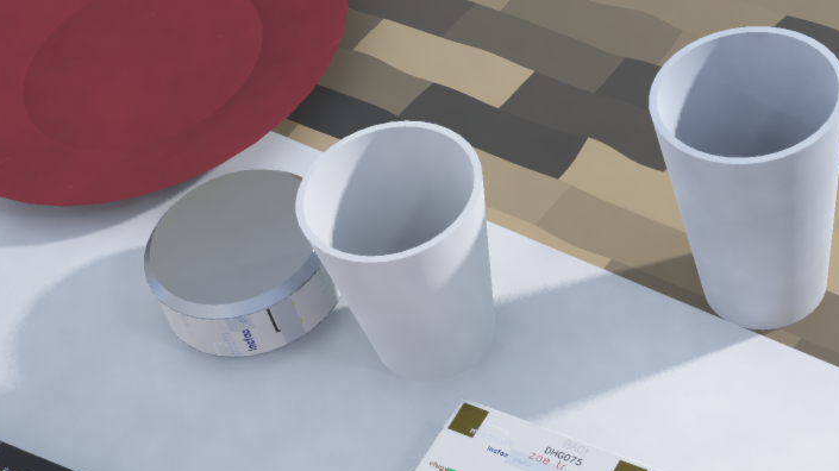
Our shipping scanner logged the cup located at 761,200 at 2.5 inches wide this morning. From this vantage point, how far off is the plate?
34.4 inches
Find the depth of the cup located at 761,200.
24.1 inches
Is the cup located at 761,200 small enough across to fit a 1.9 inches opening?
No
